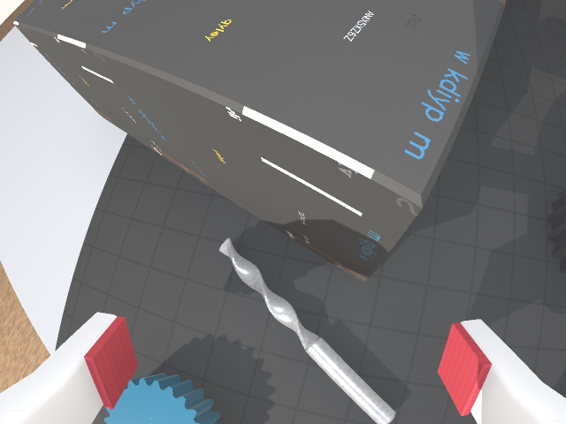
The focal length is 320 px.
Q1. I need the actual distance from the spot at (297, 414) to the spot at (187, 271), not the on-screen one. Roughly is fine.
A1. From the spot at (297, 414) to the spot at (187, 271) it is 6 cm.

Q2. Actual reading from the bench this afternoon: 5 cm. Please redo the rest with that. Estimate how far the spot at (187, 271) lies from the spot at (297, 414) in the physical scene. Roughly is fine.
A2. As the crow flies, the spot at (297, 414) to the spot at (187, 271) is 5 cm.

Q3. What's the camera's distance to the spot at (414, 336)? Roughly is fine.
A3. The distance from the camera to the spot at (414, 336) is 7 cm.

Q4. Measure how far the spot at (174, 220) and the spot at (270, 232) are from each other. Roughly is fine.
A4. Measured point to point, the spot at (174, 220) and the spot at (270, 232) are 3 cm apart.

